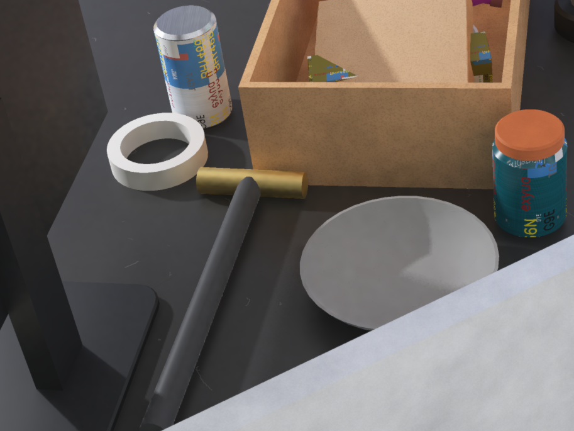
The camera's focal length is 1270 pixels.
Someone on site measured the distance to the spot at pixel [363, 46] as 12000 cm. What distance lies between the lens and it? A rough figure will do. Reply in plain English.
It looks closer to 133 cm, so I'd double-check that 12000 cm.
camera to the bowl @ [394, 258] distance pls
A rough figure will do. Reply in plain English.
That's 119 cm.
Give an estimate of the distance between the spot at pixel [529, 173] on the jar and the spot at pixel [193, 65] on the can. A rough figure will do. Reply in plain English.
Just about 39 cm.
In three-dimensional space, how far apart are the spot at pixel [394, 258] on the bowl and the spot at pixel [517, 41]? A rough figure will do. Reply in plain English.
~26 cm
